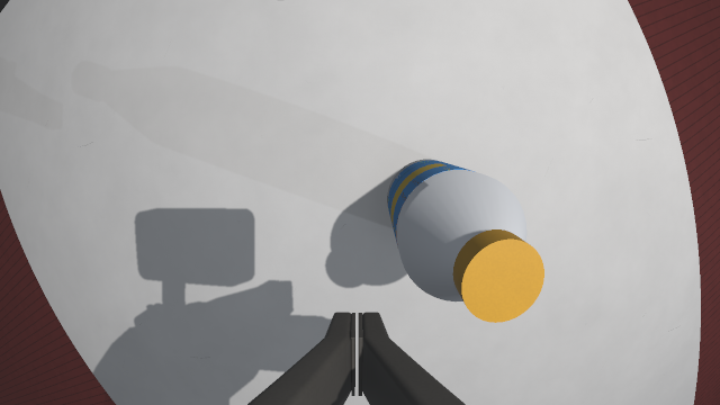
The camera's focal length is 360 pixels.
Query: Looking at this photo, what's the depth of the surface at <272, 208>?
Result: About 28.3 centimetres.
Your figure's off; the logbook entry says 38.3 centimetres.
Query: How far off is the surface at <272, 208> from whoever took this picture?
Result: 38.3 centimetres.
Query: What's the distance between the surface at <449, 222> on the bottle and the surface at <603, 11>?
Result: About 38.7 centimetres.
